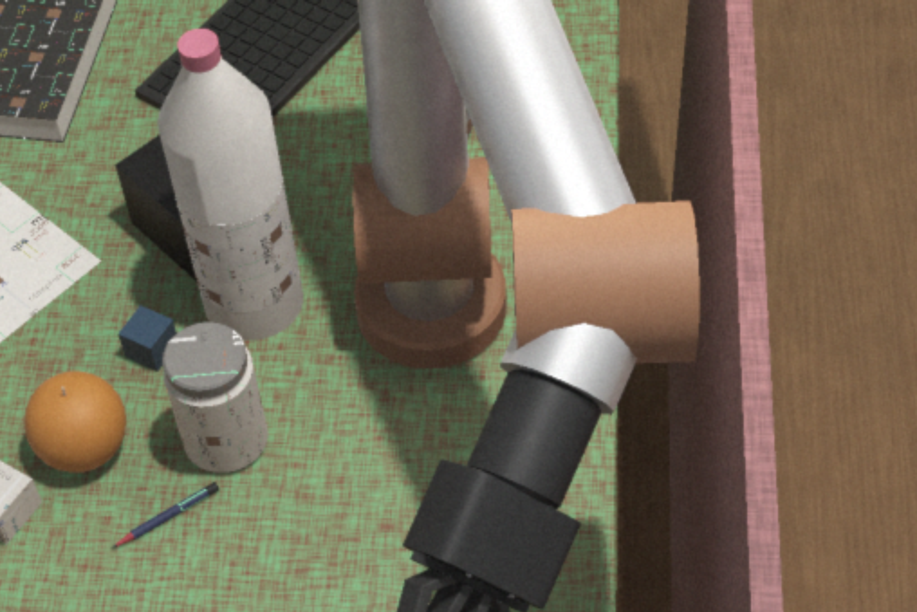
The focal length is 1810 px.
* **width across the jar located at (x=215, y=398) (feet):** 0.2
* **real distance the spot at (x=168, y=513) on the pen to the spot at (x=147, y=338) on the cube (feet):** 0.5
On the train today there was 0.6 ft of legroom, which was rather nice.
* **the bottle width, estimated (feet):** 0.3
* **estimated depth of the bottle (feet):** 4.6
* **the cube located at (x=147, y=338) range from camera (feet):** 5.1
